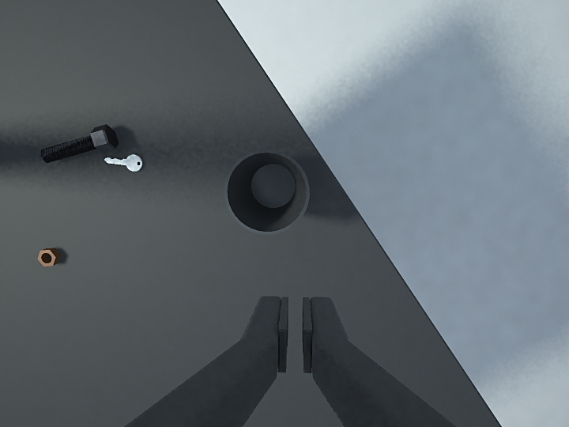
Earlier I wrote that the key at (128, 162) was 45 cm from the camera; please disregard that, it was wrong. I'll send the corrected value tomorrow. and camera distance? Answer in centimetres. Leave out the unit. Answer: 41.1
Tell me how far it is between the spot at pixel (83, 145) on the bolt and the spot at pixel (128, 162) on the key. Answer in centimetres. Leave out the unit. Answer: 4.7
